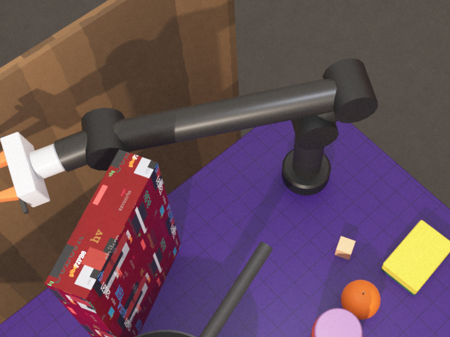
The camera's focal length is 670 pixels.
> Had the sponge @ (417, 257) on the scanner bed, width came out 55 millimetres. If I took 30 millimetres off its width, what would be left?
25 millimetres.
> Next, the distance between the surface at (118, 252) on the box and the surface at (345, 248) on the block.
~320 millimetres.
